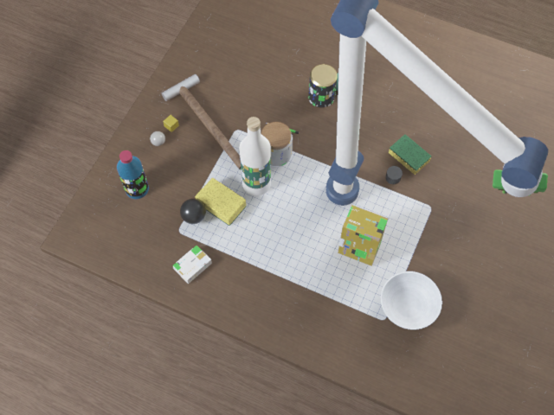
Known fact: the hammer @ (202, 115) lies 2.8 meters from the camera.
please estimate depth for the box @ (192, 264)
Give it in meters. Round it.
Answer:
2.5 meters.
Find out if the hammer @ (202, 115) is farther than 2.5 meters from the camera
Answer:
yes
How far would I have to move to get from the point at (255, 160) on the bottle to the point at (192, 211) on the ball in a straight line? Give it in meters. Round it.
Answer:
It comes to 0.3 meters.
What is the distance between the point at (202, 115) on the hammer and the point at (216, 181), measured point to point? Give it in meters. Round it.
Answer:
Straight line: 0.3 meters.
